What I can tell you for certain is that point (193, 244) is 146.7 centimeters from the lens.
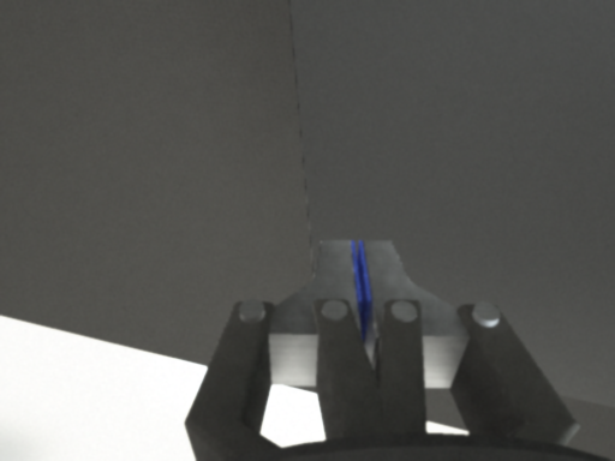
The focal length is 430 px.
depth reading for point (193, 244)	146.7 centimeters
